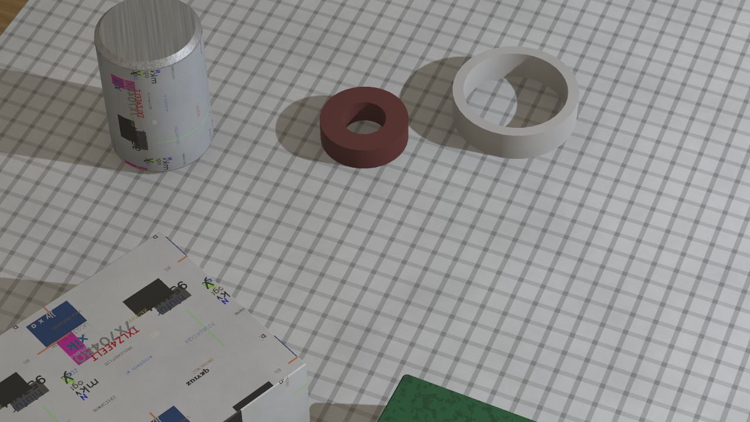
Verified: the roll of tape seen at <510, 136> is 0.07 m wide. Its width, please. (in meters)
0.07 m
